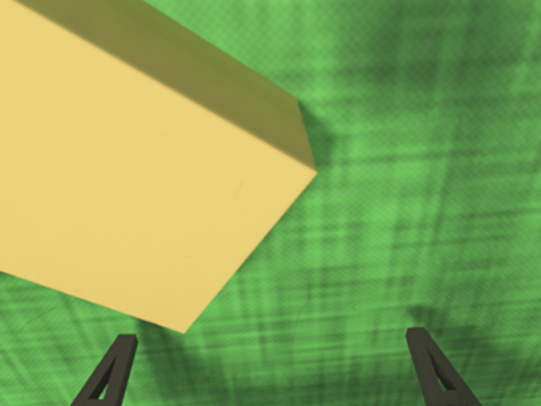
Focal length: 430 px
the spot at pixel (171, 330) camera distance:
137 millimetres
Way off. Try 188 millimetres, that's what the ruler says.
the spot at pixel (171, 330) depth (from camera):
188 millimetres
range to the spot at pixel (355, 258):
170 millimetres
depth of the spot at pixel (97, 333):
186 millimetres
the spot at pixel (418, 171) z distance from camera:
147 millimetres
